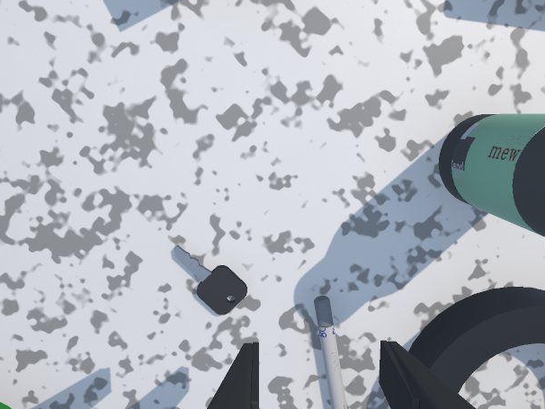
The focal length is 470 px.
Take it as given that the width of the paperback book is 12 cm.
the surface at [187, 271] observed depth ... 22.4 cm.
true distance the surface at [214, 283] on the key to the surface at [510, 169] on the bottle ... 13.4 cm.
